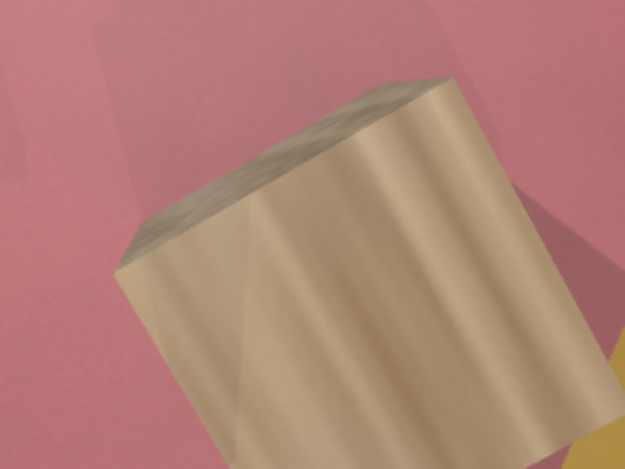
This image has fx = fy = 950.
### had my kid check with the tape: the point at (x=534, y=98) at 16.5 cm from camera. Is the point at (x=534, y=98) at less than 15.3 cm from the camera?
No.

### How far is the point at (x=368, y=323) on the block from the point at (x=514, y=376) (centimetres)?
1.9

